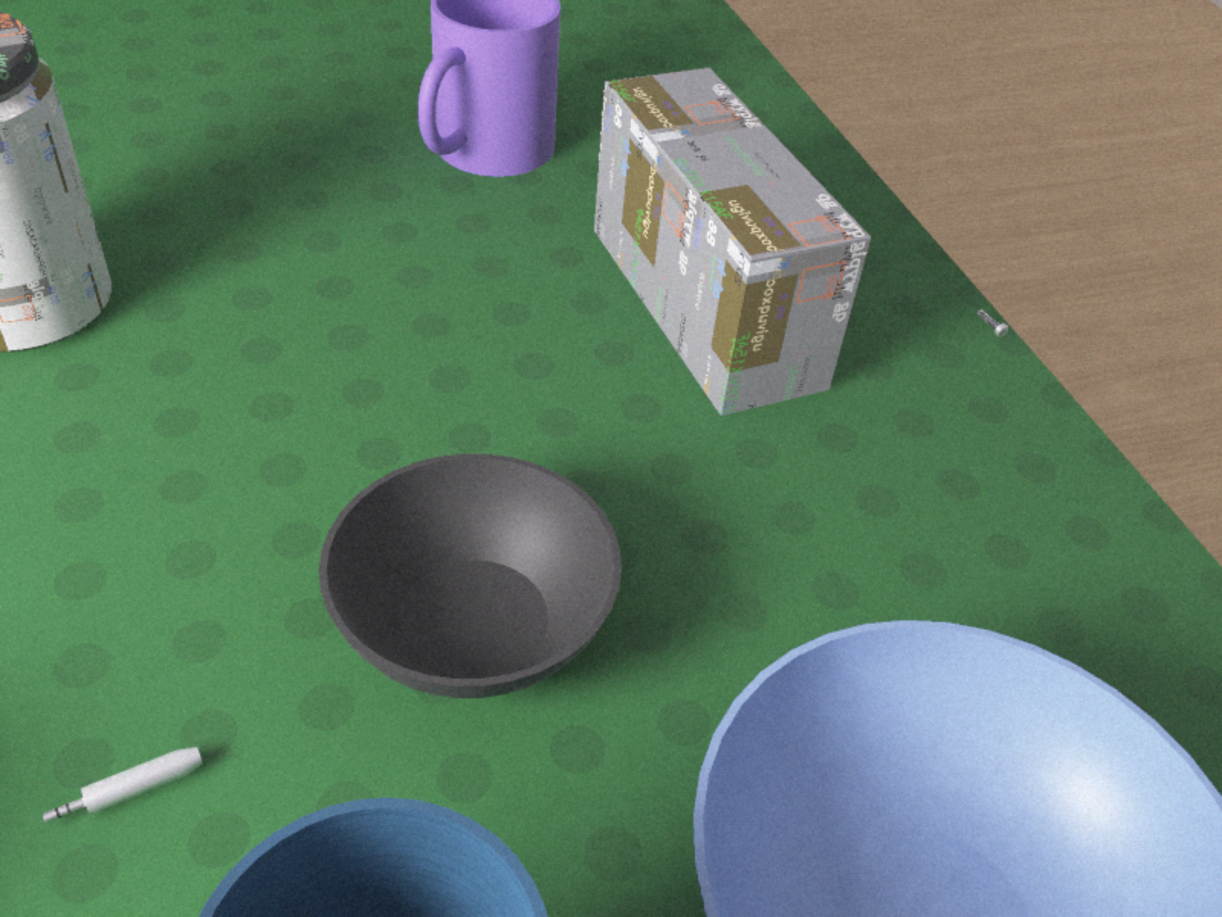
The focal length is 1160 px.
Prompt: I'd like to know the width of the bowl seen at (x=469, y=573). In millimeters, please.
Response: That'd be about 115 mm.

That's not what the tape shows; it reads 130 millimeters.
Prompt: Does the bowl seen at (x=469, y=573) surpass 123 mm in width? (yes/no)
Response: Yes

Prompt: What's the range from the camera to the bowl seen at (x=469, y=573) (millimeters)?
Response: It's 561 mm away.

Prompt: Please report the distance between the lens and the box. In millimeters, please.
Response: 604 mm.

